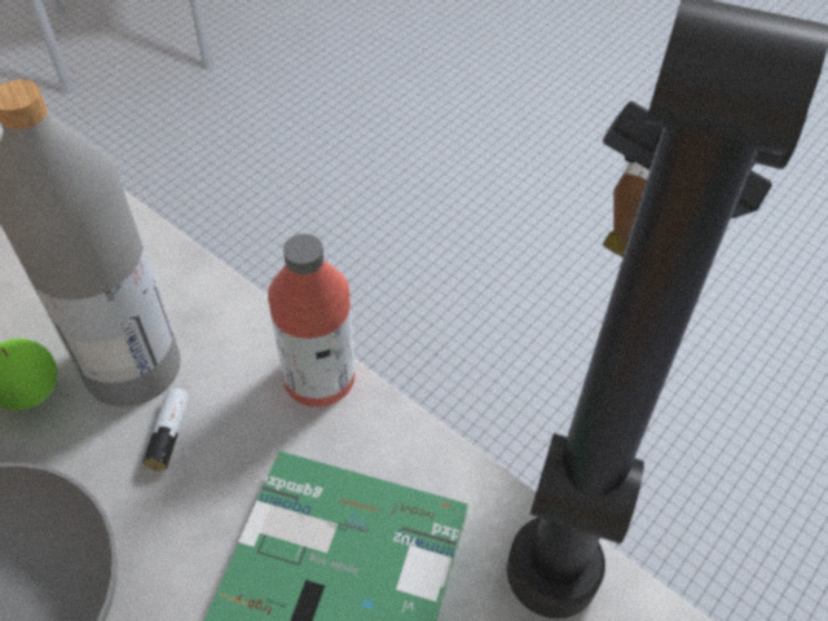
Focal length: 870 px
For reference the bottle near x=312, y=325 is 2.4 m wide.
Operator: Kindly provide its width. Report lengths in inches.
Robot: Roughly 2.4 in. The 2.4 m figure must have the wrong number or unit.
